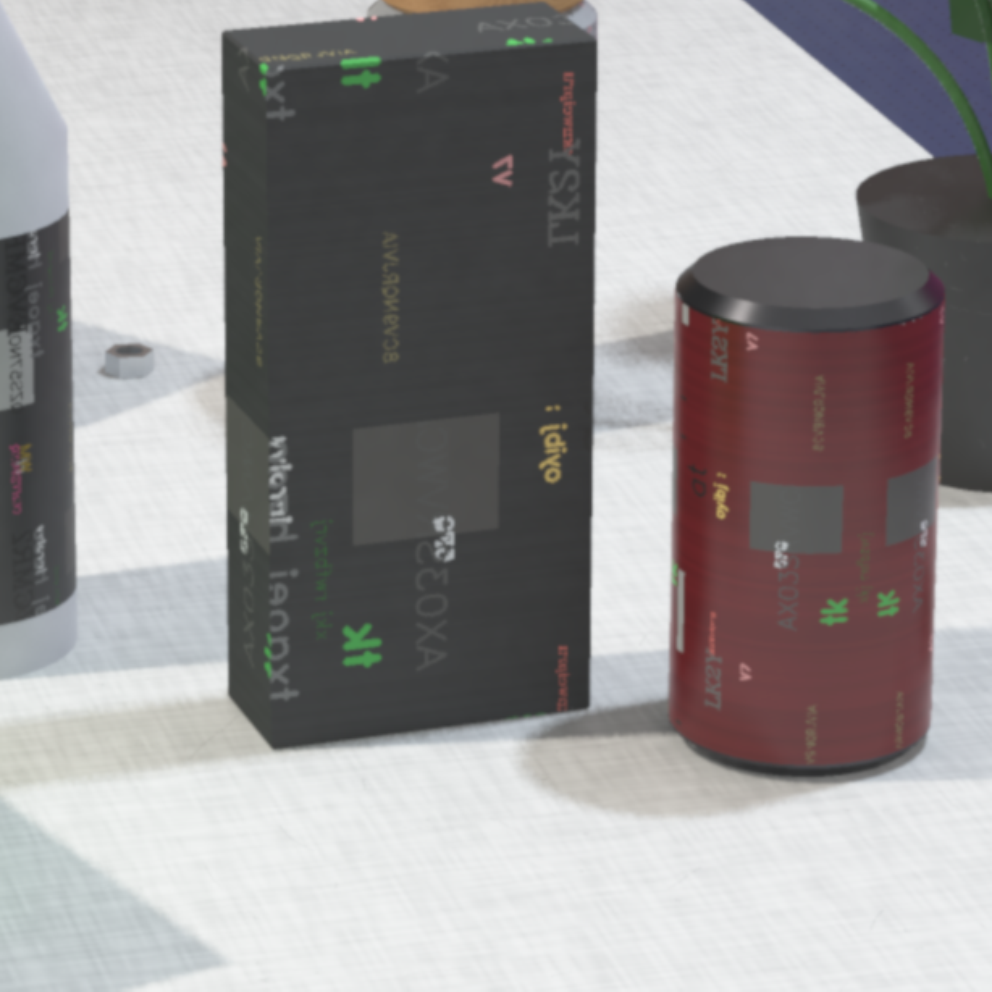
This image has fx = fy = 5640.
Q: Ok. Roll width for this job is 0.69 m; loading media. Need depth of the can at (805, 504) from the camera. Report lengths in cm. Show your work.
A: True span ≈ 6.5 cm
Edge pixels: (671, 504), (937, 508)
Span in pixels = sqrt((937 - 671)^2 + (508 - 504)^2) = 266 px
Distance from the camera = focal length * true span / span in pixels = 5640 * 6.5 / 266 = 137.8 cm
